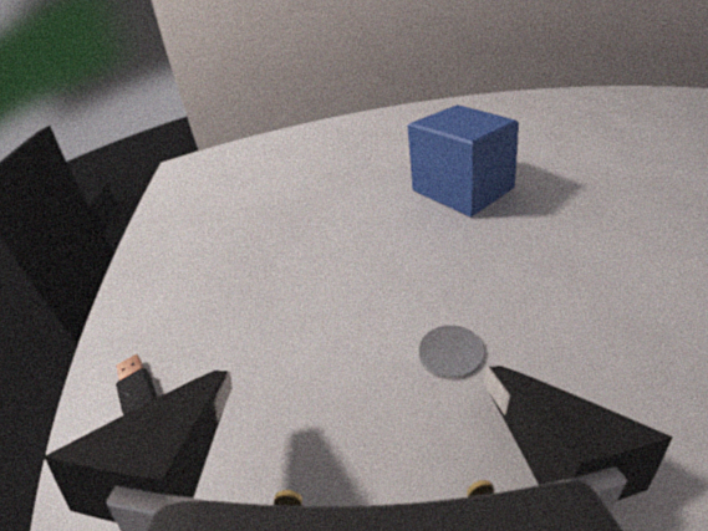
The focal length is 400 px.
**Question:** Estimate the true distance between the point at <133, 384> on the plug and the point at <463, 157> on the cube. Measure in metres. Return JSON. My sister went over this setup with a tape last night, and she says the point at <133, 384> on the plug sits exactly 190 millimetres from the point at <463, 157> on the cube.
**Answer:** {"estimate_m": 0.19}

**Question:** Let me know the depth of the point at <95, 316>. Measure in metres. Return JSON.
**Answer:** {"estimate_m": 0.195}

